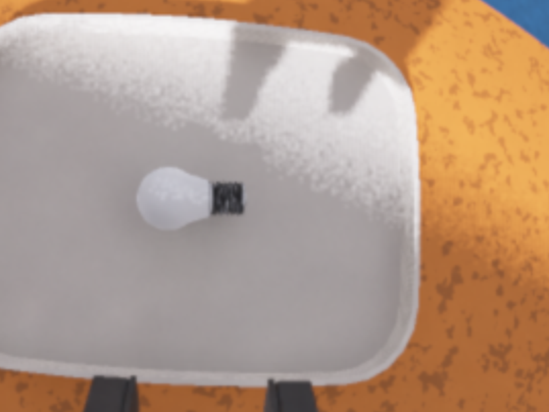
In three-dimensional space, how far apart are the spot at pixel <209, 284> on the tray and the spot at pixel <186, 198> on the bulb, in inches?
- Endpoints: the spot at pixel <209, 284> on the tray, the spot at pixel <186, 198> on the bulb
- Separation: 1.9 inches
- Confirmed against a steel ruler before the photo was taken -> 1.9 inches.
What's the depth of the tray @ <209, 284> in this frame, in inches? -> 8.6 inches.
